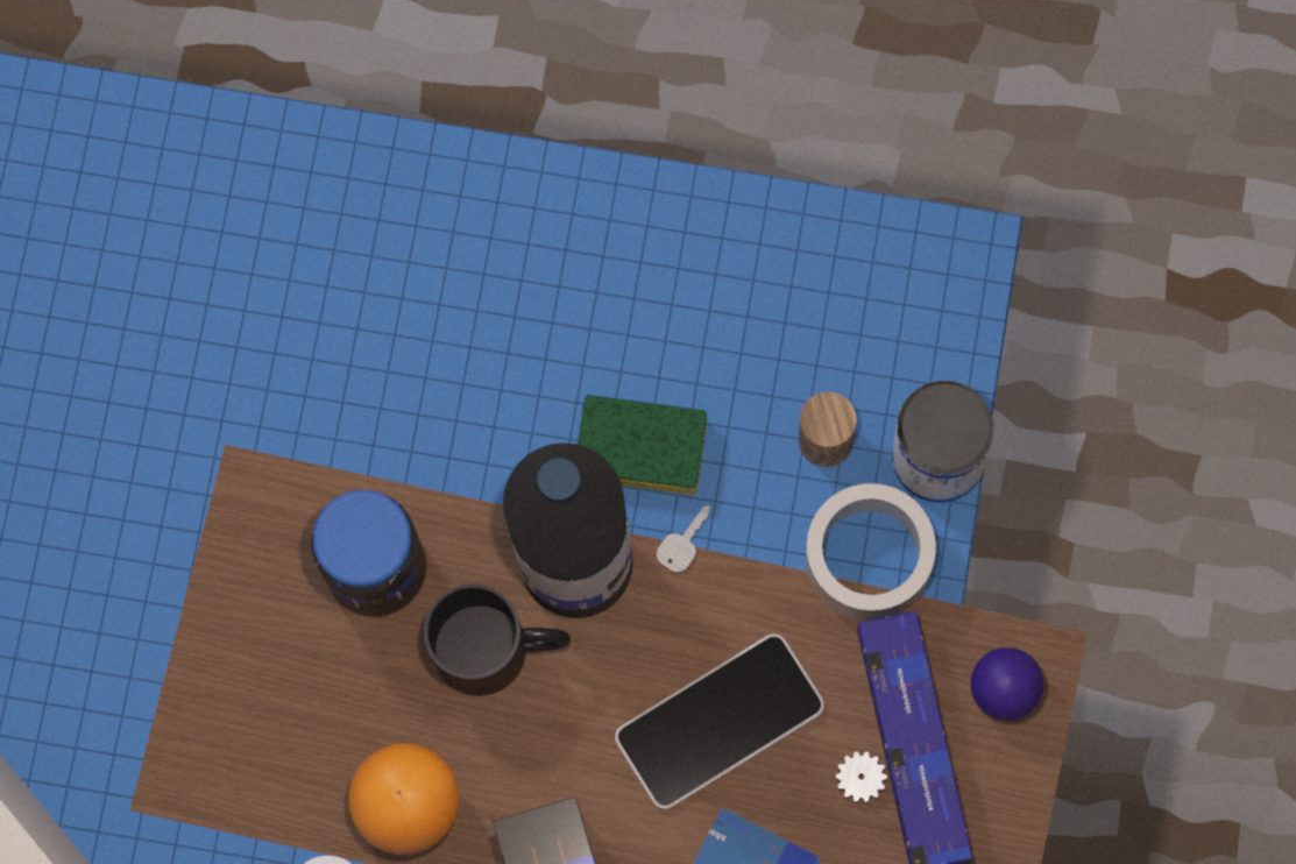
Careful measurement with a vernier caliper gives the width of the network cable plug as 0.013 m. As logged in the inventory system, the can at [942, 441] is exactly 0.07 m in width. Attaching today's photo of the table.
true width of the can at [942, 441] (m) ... 0.07
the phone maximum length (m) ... 0.15
